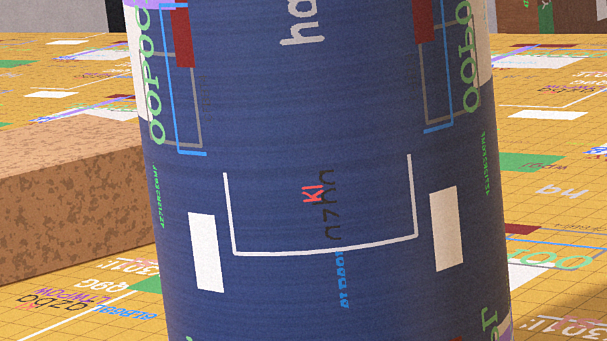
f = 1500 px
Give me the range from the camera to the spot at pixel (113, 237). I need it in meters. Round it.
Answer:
approximately 0.48 m
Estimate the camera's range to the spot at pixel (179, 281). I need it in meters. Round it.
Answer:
approximately 0.27 m
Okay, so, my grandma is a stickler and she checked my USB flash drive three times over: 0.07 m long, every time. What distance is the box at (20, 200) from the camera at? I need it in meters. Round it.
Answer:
approximately 0.46 m
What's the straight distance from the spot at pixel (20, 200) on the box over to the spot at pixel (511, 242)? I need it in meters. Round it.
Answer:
approximately 0.15 m
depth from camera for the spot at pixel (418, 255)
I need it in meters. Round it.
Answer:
approximately 0.26 m
